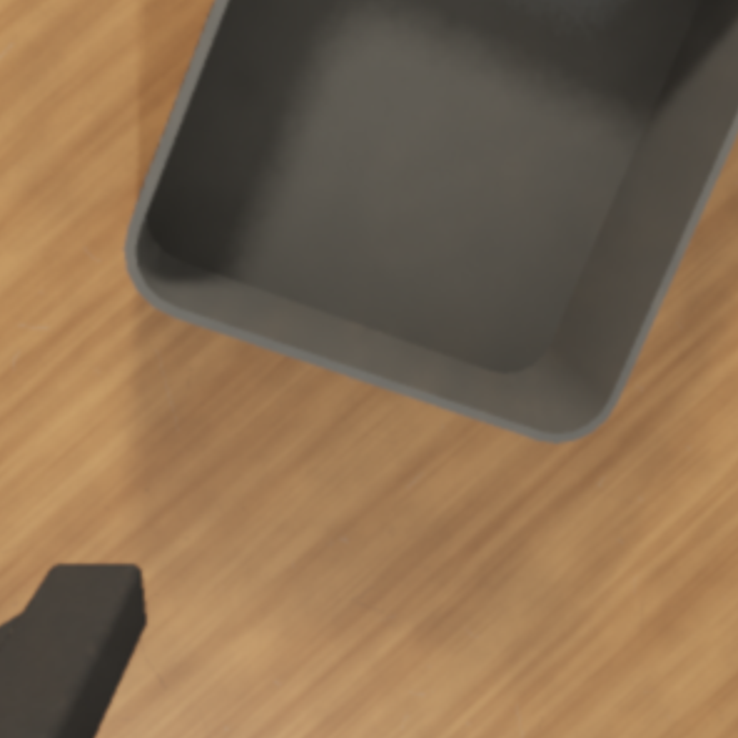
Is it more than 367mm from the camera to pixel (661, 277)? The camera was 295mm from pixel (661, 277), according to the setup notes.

No

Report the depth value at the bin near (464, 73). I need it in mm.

That's 323mm.

